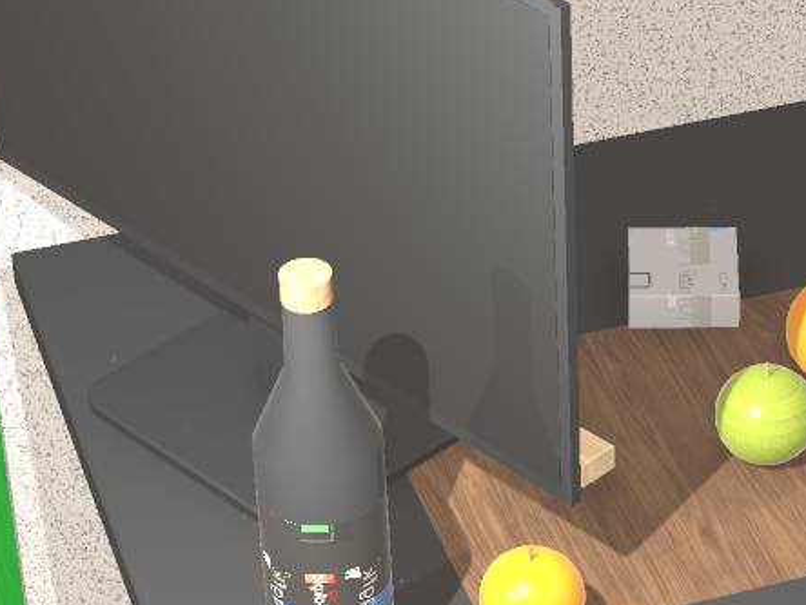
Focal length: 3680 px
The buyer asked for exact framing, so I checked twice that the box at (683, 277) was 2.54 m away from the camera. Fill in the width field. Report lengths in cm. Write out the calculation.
Distance from the camera = 254.0 cm (your figure)
Edge pixels: (629, 277), (737, 277)
Apparent span = 737 - 629 = 108 px
Actual span = distance from the camera * apparent span / focal length = 254.0 * 108 / 3680 = 7.5 cm
